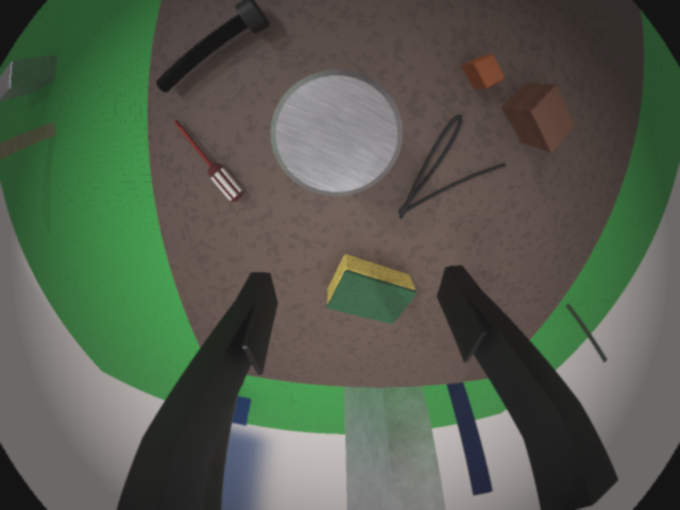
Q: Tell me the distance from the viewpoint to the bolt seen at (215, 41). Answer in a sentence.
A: The bolt seen at (215, 41) sits 135 millimeters from the camera.
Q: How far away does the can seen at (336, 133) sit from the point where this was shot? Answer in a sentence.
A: The depth of the can seen at (336, 133) is 117 millimeters.
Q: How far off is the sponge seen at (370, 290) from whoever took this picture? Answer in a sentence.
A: Relative to the camera, the sponge seen at (370, 290) sits at a depth of 276 millimeters.
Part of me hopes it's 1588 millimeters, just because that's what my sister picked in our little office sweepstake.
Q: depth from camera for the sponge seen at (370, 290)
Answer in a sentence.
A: The distance between the lens and the sponge seen at (370, 290) is 276 millimeters.
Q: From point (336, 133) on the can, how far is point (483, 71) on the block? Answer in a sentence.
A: Point (336, 133) on the can and point (483, 71) on the block are 172 millimeters apart.
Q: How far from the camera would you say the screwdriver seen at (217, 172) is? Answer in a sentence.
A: The z-distance from the camera to the screwdriver seen at (217, 172) is 214 millimeters.
